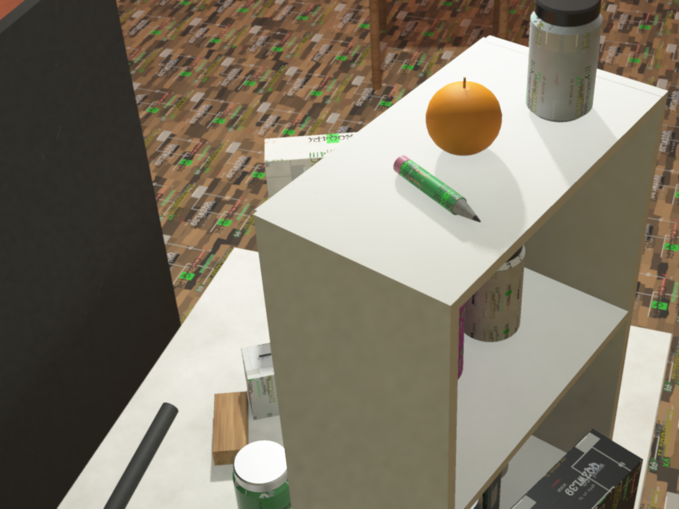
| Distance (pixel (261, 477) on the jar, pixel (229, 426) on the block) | 234 mm |
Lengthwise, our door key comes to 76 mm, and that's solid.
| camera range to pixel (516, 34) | 3577 mm |
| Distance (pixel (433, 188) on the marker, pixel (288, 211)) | 120 mm |
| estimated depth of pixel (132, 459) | 1273 mm |
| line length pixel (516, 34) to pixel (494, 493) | 2553 mm |
